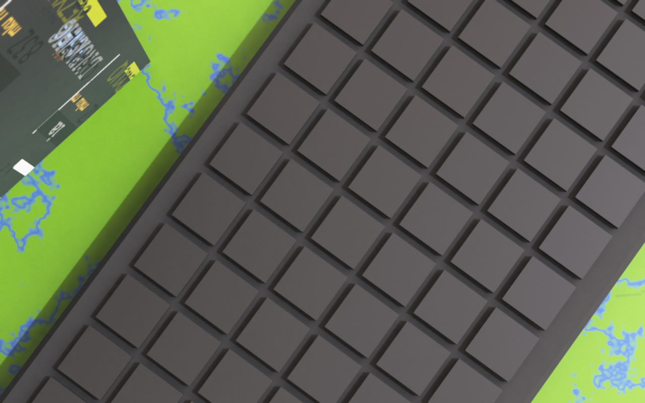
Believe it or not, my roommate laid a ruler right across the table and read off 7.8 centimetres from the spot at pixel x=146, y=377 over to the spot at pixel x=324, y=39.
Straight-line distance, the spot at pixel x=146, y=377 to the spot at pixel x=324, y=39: 7.8 centimetres.
